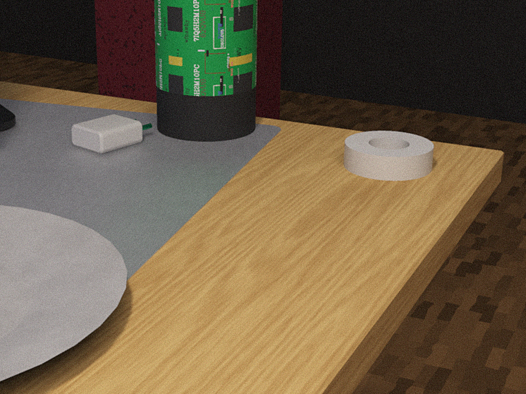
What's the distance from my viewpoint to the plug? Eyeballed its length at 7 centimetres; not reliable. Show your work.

True size ≈ 5.9 cm
Endpoints: (73, 142), (141, 125)
Size in the image = sqrt((141 - 73)^2 + (142 - 125)^2) = 70 px
Focal length ≈ 950 px
Distance = focal length * true size / size in the image = 950 * 5.9 / 70 = 80.1 cm
